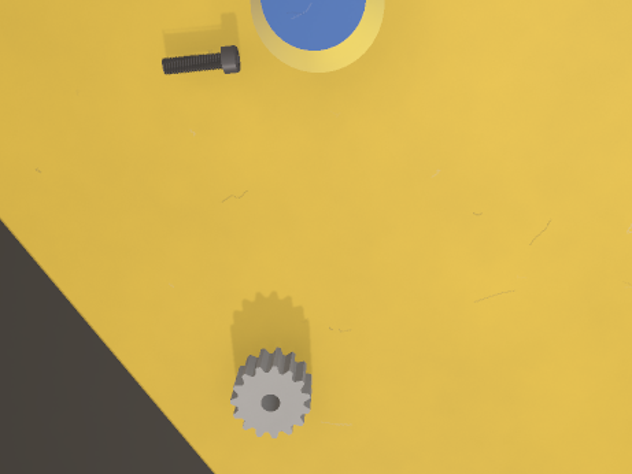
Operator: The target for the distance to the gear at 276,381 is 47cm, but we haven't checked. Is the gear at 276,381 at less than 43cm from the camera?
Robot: yes
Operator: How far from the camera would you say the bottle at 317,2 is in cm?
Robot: 20cm
